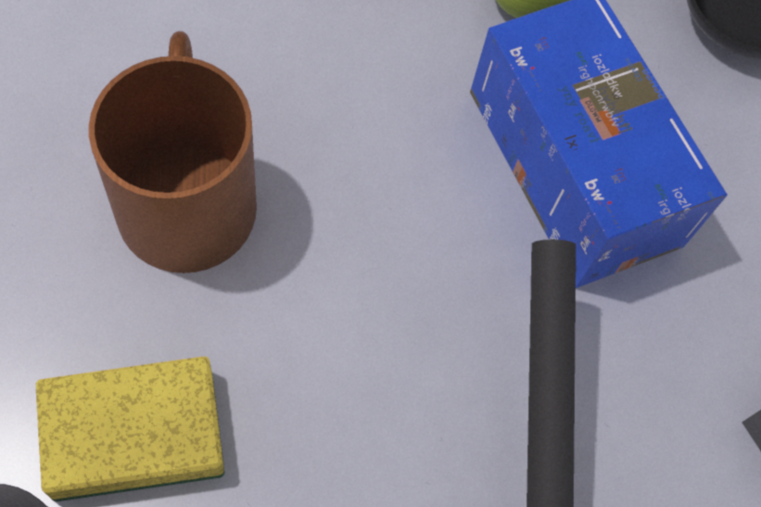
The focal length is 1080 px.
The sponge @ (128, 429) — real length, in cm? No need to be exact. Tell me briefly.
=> Along its longest axis, the sponge @ (128, 429) measures 9 centimetres.
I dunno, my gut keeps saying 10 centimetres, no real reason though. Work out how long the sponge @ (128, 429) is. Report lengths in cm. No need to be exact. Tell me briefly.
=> The span of the sponge @ (128, 429) along its longest direction is 9 centimetres.
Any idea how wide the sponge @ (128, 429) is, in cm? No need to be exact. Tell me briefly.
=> Edge to edge, the sponge @ (128, 429) spans 6 centimetres.
